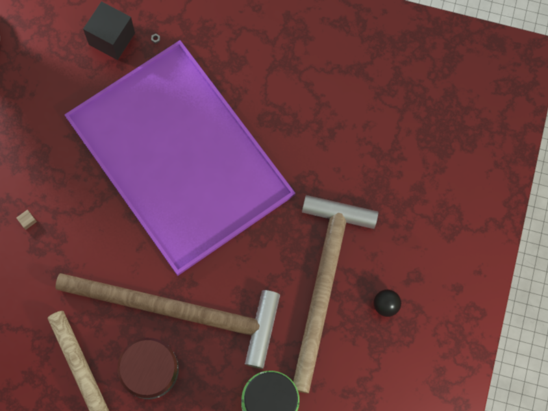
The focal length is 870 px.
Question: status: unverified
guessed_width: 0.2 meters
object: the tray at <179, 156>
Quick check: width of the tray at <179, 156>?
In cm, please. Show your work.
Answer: Distance from the camera ≈ 133.5 cm
Endpoints: (121, 195), (235, 115)
Apparent size = √((235 − 121)² + (195 − 115)²) = 139 px
Physical size = distance from the camera × apparent size / focal length = 133.5 × 139 / 870 = 21.3 cm
